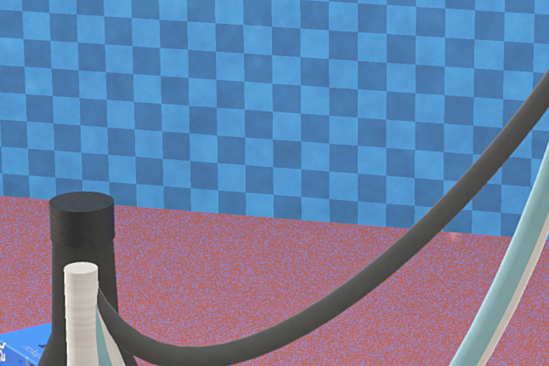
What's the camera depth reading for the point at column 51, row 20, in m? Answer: 4.8 meters
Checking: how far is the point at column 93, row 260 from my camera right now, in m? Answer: 1.24 meters
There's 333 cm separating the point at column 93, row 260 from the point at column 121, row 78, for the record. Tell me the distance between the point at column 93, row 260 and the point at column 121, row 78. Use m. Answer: 3.33 meters
